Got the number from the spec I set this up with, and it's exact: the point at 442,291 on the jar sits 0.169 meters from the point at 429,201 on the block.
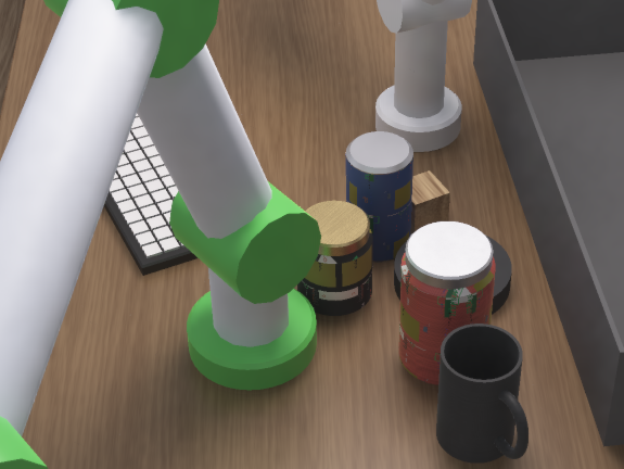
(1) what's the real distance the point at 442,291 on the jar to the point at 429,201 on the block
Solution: 0.169 meters
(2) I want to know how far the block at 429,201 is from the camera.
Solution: 1.068 meters
